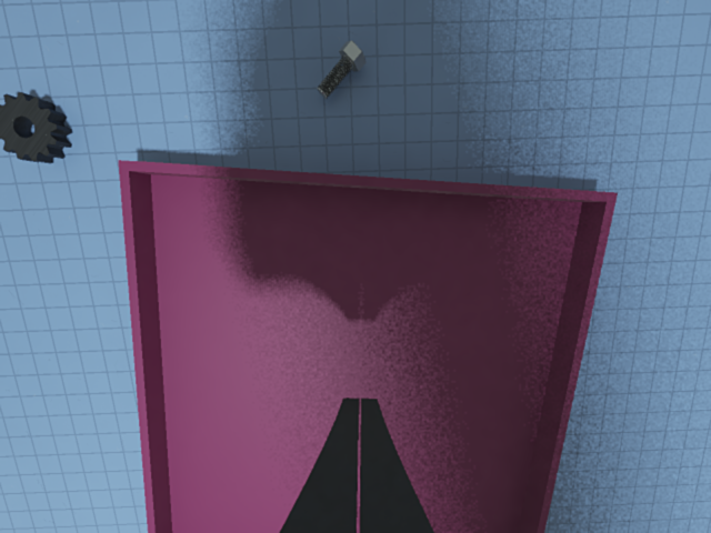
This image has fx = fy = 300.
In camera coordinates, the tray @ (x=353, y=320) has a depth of 19.2 cm.
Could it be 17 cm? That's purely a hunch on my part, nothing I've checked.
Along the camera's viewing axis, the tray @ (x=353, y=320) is 19.2 cm out.
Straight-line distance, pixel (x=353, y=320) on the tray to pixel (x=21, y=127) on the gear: 21.4 cm.
